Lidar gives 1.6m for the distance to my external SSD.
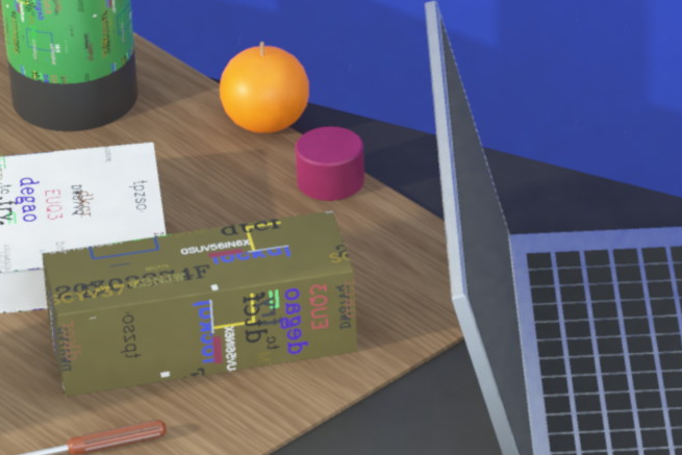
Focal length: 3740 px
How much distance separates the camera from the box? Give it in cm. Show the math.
Real span ≈ 19.2 cm
Opposite edges: (49, 325), (353, 280)
Apparent span = √((353 − 49)² + (325 − 280)²) = 307 px
Depth = focal length × real span / apparent span = 3740 × 19.2 / 307 = 233.9 cm
